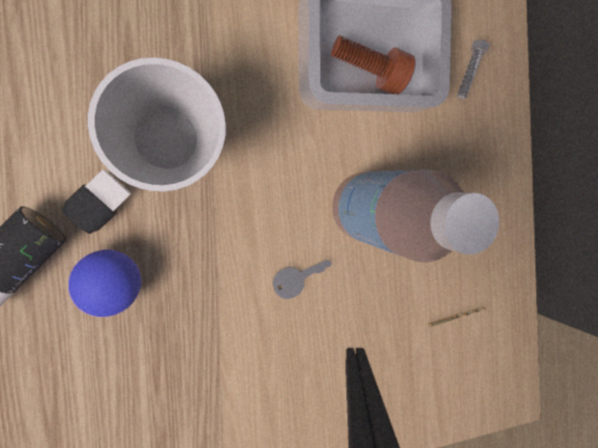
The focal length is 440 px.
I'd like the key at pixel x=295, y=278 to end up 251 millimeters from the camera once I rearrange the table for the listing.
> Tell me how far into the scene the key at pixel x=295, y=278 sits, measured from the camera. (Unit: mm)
Around 335 mm.
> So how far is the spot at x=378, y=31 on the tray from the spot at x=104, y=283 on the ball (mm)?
Around 260 mm.
